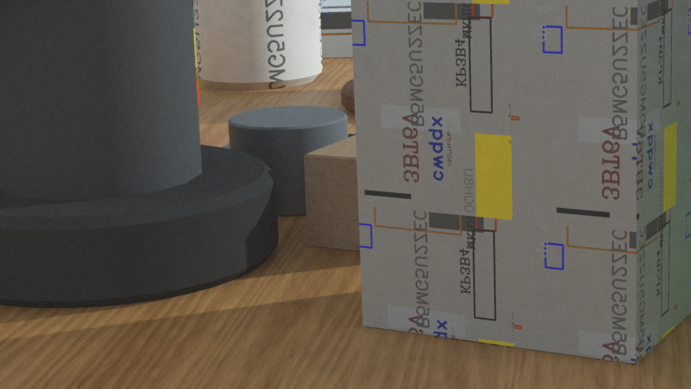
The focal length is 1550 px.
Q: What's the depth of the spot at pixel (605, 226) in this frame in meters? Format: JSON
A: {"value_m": 0.487}
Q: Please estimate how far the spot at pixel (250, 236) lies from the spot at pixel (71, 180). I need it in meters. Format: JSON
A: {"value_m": 0.072}
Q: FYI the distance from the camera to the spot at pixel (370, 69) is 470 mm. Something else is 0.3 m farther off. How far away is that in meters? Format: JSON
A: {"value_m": 0.77}
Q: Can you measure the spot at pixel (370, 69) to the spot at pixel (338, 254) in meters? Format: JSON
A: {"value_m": 0.124}
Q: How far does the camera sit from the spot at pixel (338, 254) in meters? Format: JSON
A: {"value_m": 0.578}
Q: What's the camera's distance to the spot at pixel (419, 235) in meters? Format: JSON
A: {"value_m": 0.474}
